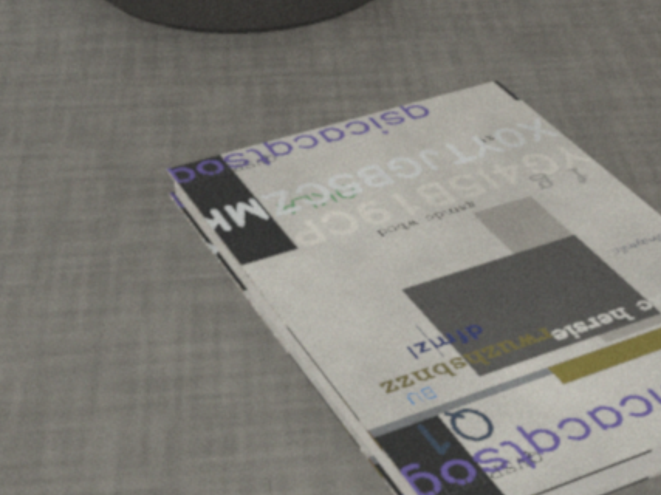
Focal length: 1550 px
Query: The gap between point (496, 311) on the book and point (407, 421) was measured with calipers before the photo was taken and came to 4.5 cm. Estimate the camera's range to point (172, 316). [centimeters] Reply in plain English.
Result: Depth: 38.7 cm.
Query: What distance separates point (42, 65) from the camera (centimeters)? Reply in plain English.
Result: The depth is 49.7 cm.
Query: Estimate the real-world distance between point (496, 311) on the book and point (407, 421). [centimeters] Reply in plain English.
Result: I get 4.5 cm.
